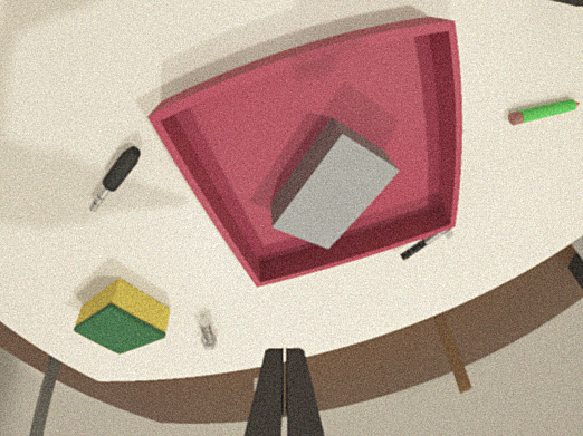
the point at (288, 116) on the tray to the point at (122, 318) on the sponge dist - 0.216m
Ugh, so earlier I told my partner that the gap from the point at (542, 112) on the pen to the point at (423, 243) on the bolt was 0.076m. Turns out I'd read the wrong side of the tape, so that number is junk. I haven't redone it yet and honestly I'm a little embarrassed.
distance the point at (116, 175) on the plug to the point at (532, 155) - 0.318m
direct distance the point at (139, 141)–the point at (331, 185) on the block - 0.116m
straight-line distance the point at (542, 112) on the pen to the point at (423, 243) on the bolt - 0.146m
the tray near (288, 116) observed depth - 0.152m
